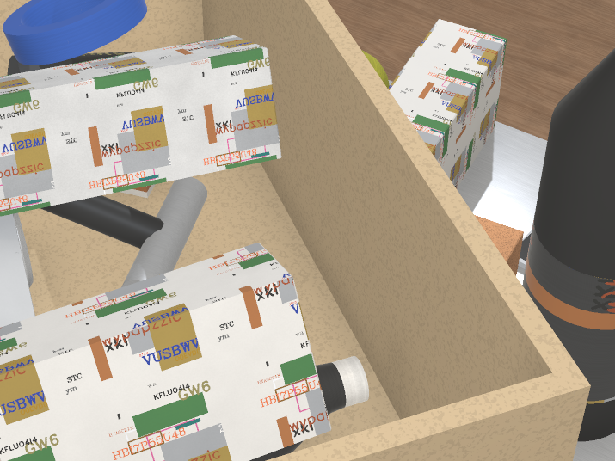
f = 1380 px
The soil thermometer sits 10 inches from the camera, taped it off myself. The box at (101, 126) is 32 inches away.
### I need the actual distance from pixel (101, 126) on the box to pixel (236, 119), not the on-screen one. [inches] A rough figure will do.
3

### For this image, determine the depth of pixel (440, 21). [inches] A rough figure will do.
43

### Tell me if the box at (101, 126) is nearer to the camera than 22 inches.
no

